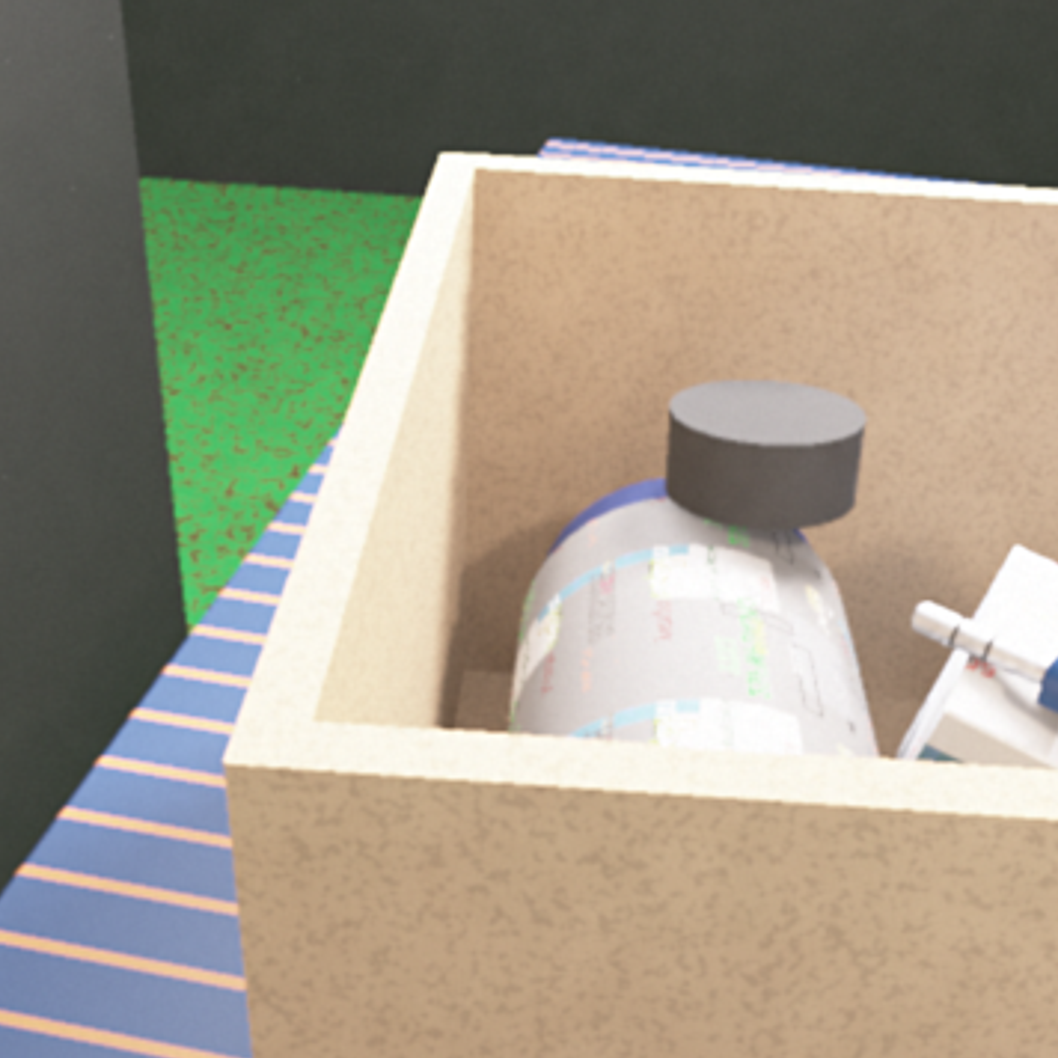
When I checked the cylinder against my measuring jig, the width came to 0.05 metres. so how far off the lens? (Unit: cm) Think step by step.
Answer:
Physical size = 5.0 cm (given)
Opposite edges: (667, 454), (860, 454)
Apparent size = 860 - 667 = 193 px
Focal length ≈ 1460 px
Depth = focal length · physical size / apparent size = 1460 · 5.0 / 193 = 37.8 cm
